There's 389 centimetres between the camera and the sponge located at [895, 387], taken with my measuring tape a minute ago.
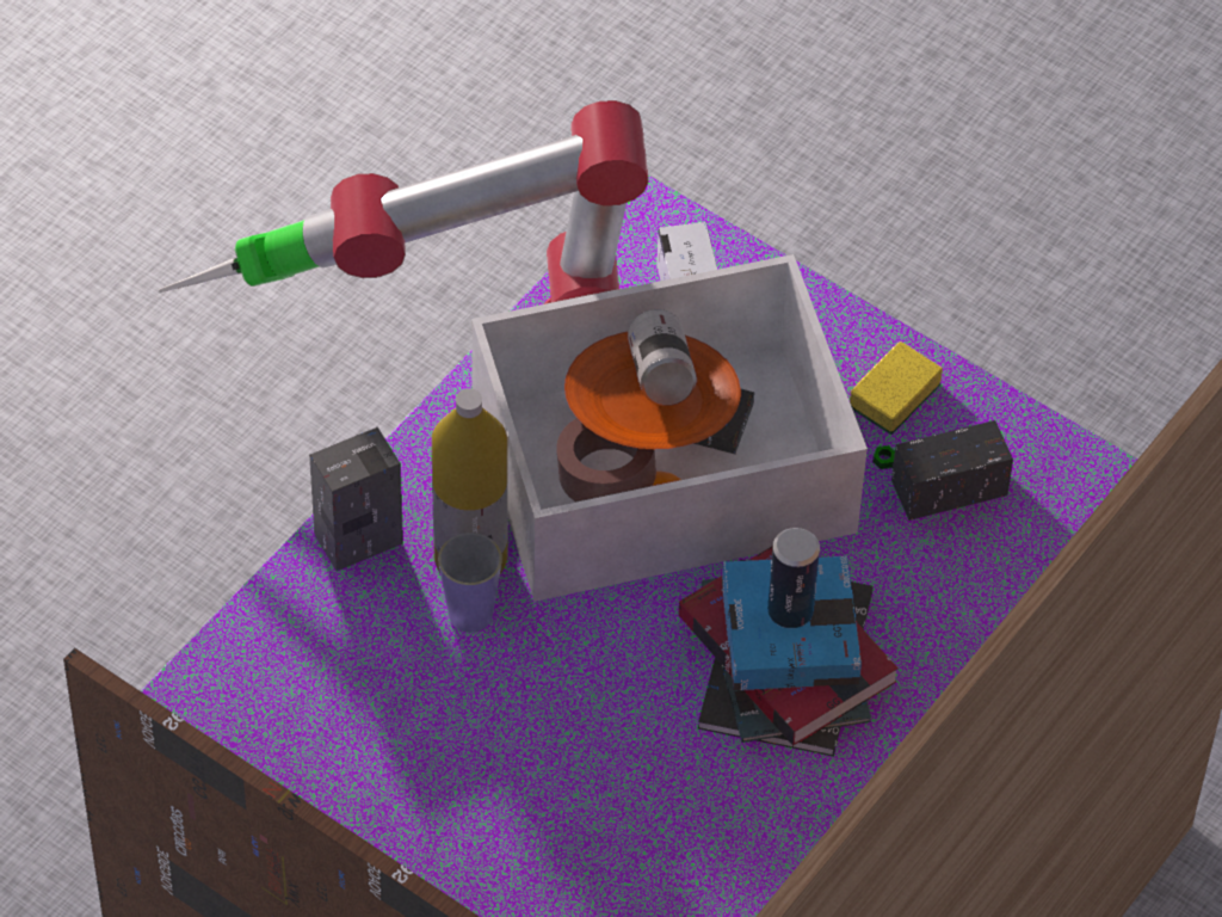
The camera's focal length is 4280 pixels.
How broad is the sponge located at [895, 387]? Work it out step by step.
Distance = 389.0 cm (as stated)
Endpoints: (874, 366), (916, 408)
Size in pixels = sqrt((916 - 874)^2 + (408 - 366)^2) = 59 px
Physical size = distance * size in pixels / focal length = 389.0 * 59 / 4280 = 5.4 cm
